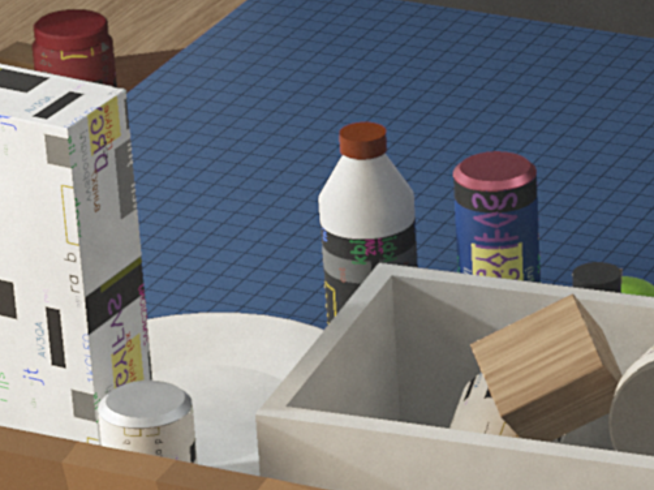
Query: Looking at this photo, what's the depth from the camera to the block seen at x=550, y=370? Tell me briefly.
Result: Roughly 2.24 meters from the viewpoint.
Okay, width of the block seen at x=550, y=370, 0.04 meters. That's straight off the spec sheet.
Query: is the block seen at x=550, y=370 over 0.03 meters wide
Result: Yes
